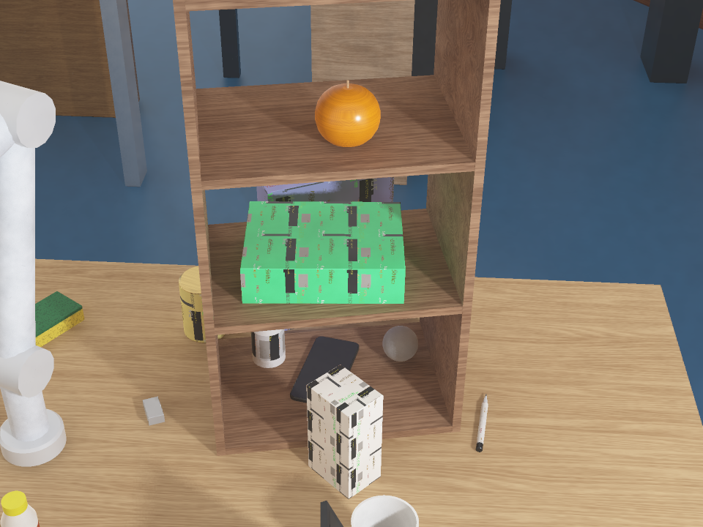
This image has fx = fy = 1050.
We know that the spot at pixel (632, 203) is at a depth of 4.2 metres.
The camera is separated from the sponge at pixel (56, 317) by 2.12 metres.
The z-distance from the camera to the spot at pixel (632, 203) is 4.2 metres.
